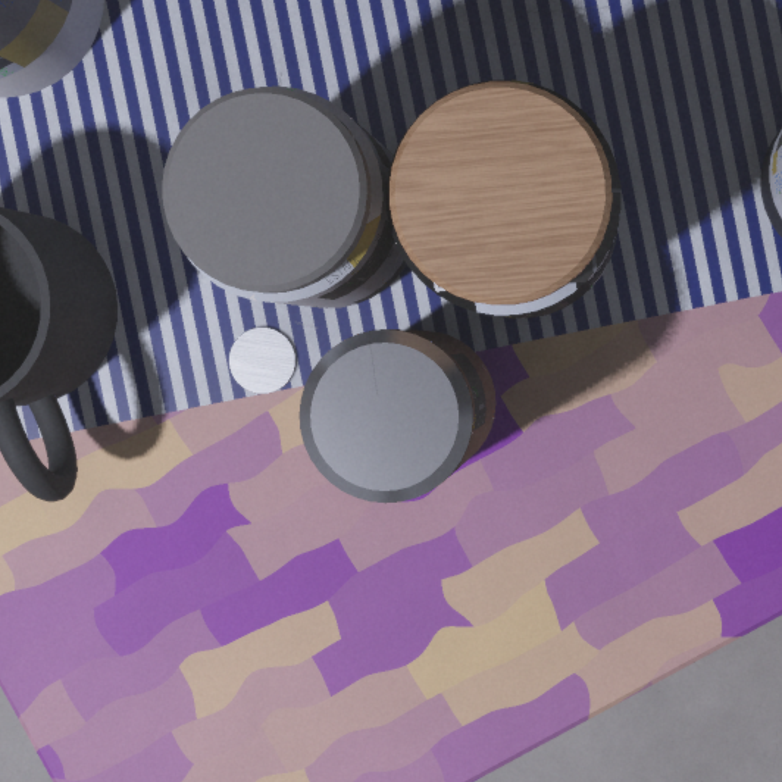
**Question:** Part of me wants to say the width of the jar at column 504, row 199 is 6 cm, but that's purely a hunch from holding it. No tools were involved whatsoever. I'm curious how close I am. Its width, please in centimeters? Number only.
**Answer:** 7.2

